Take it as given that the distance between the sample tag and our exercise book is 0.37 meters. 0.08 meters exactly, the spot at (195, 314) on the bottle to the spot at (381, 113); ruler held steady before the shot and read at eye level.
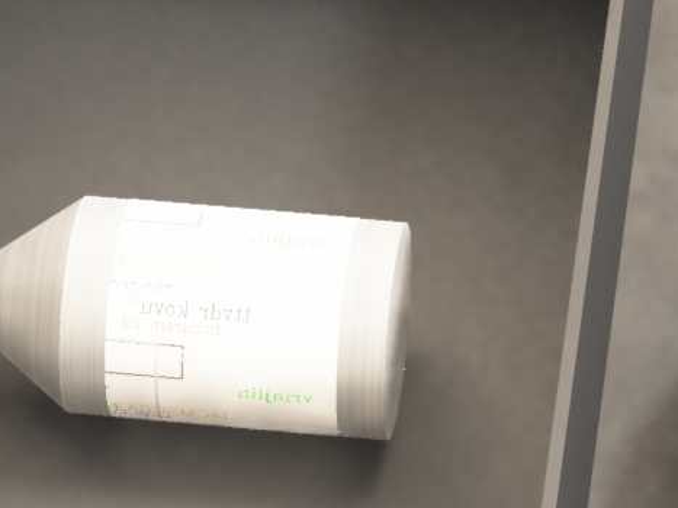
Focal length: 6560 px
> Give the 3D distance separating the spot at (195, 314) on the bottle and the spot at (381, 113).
0.08 meters.
